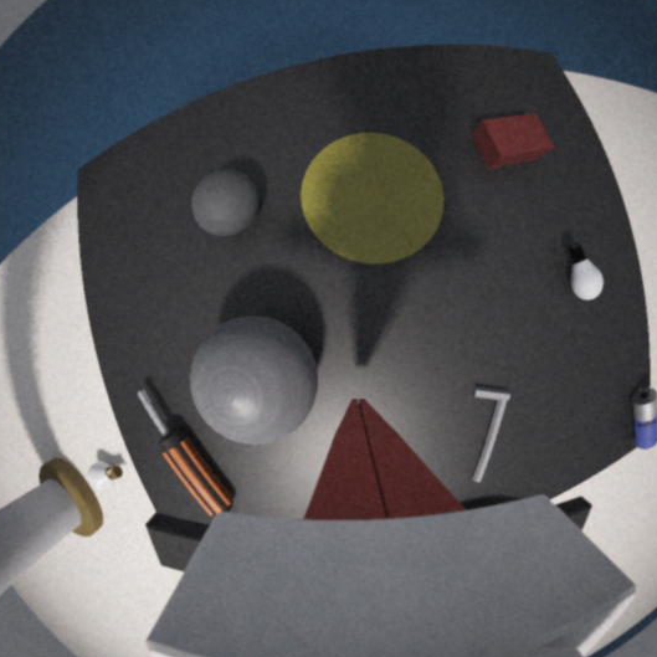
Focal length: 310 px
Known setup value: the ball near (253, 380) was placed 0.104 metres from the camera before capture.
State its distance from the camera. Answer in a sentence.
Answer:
It's 0.104 metres.
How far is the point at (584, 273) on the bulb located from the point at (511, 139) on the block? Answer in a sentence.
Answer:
It comes to 0.082 metres.
